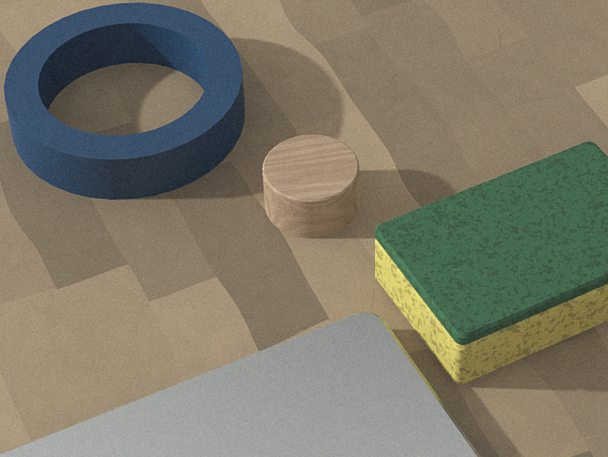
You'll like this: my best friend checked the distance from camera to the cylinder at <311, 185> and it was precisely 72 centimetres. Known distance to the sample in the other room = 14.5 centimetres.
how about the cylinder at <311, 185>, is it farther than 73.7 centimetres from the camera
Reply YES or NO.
NO
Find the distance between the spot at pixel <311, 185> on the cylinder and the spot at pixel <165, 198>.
about 6.8 centimetres
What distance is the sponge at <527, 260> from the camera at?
about 67.8 centimetres
